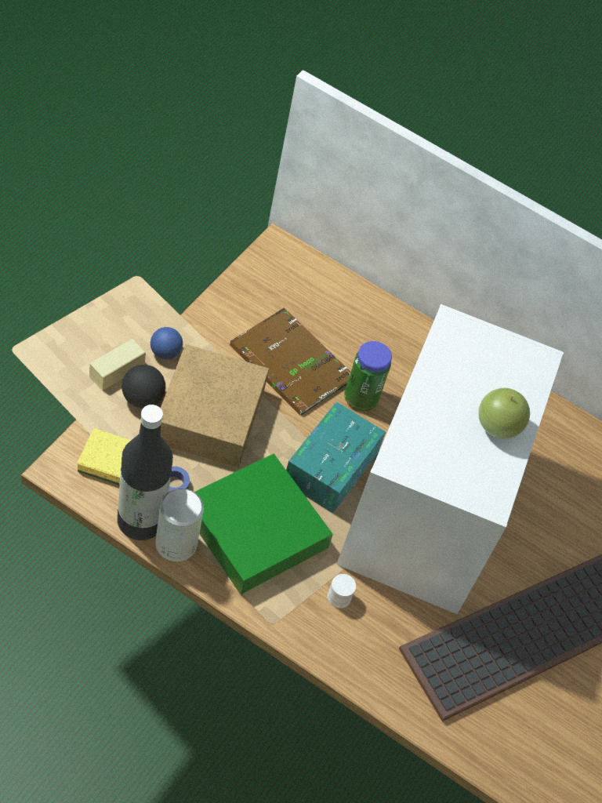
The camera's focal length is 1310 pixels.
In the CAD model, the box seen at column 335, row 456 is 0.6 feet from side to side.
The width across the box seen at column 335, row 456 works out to 0.6 feet.
